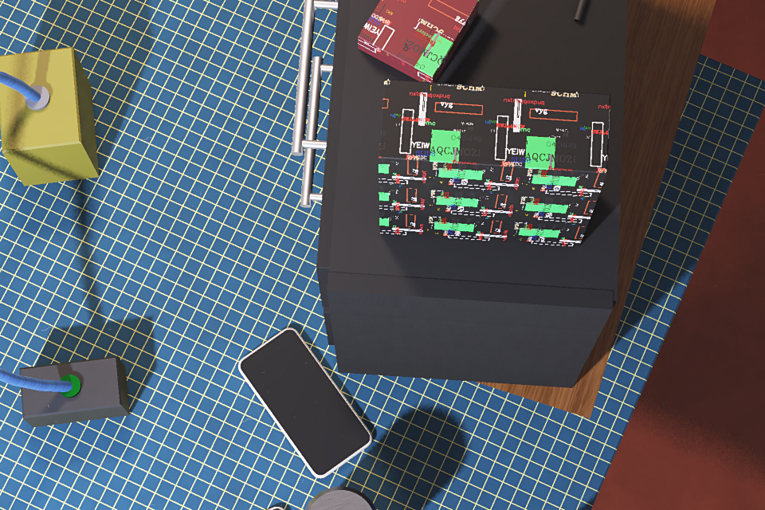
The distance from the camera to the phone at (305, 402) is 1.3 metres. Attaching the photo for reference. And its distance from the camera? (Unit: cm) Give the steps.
Depth ~ 130.0 cm, as given
Answer: 130.0 cm
